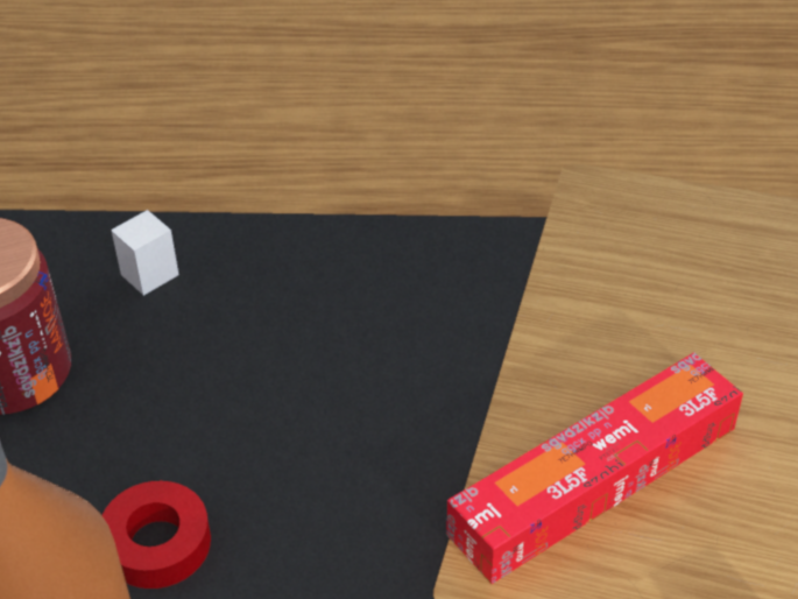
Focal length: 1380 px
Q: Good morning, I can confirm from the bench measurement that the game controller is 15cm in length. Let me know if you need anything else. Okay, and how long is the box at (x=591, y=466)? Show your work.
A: Distance from the camera: about 82.8 cm
Edge pixels: (459, 548), (726, 378)
Size in pixels = sqrt((726 - 459)^2 + (548 - 378)^2) = 317 px
Real size = distance from the camera * size in pixels / focal length = 82.8 * 317 / 1380 = 19.0 cm
